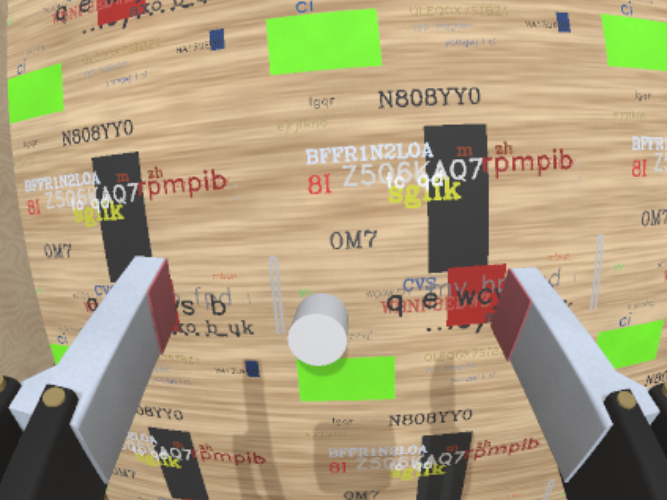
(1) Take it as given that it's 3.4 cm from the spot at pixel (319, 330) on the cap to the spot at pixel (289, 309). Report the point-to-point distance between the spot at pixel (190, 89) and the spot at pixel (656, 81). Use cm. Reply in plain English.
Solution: Straight line: 27.1 cm.
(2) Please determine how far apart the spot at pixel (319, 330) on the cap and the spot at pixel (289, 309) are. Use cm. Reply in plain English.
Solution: Straight line: 3.4 cm.
